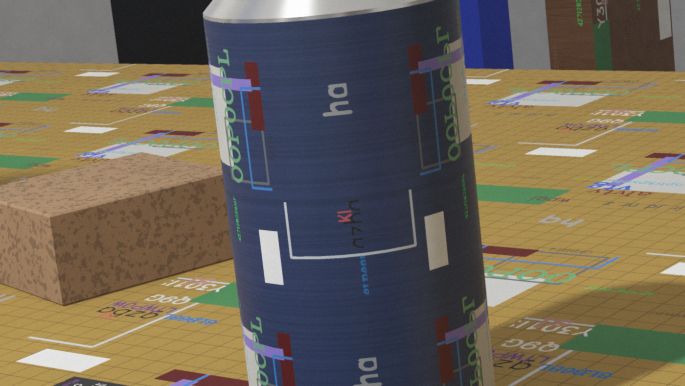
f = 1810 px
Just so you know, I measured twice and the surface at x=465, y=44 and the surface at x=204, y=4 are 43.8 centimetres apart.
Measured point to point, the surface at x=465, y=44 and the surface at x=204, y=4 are 43.8 centimetres apart.
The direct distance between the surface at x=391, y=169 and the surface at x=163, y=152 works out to 54.1 centimetres.
